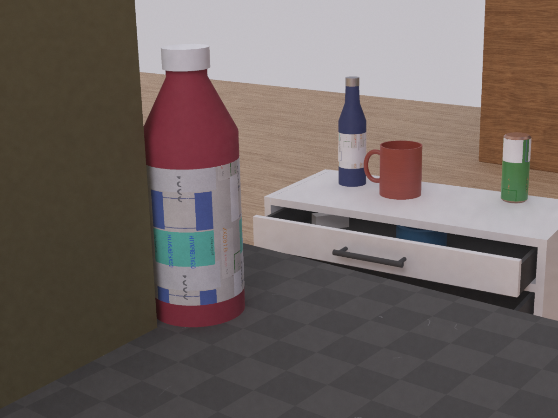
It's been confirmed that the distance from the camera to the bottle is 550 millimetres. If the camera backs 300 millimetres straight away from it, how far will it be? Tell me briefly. It works out to 850 millimetres.
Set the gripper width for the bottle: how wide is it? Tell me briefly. 58 millimetres
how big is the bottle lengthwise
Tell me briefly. It's 178 millimetres long.
